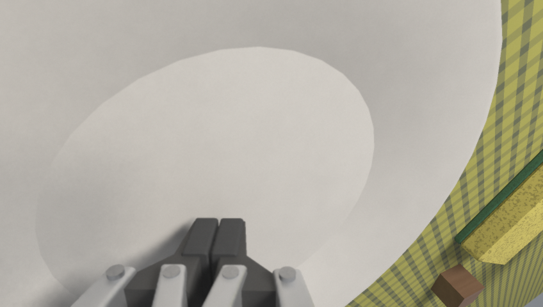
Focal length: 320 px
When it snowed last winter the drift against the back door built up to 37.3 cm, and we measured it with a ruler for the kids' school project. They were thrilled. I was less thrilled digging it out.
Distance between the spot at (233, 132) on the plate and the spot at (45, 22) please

5.5 cm.

